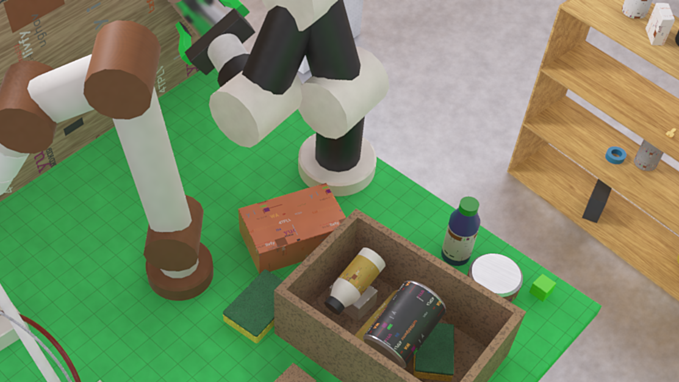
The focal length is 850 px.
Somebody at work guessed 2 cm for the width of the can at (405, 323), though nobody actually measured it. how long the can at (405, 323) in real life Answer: 11.6 cm
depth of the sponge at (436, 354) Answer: 127.3 cm
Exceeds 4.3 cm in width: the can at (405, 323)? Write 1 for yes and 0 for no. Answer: 1
